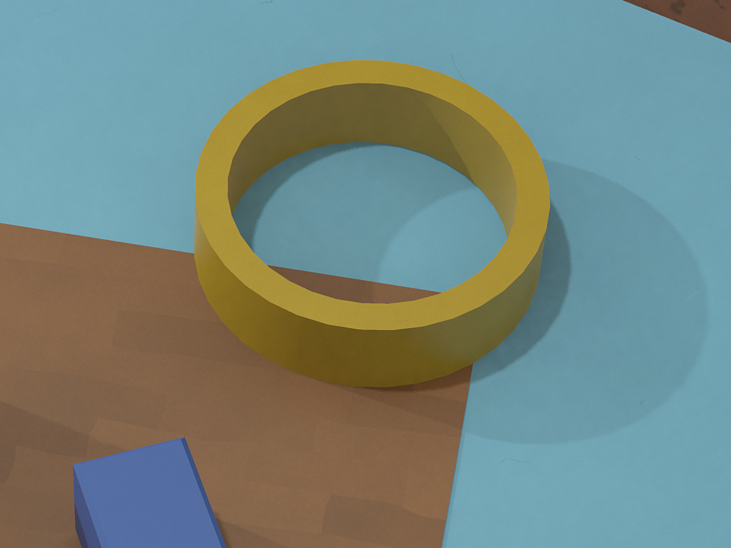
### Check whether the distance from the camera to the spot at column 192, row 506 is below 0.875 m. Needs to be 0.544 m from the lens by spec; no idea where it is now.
Yes

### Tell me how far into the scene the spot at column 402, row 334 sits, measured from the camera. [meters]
0.755 m

